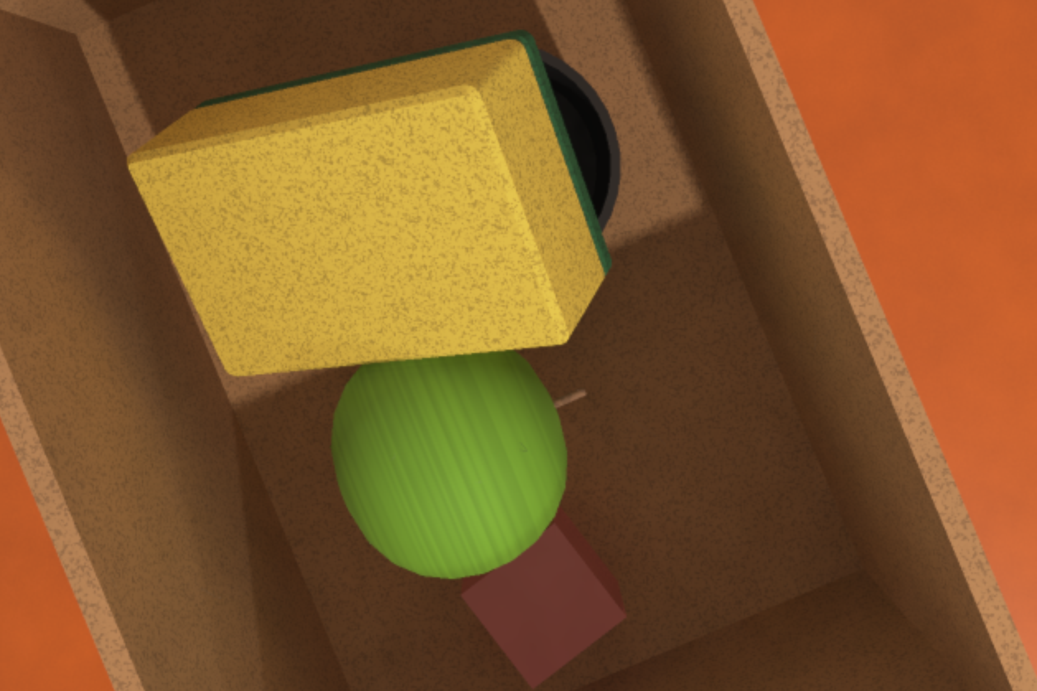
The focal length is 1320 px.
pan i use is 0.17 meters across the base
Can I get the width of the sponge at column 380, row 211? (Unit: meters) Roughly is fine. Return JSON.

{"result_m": 0.08}

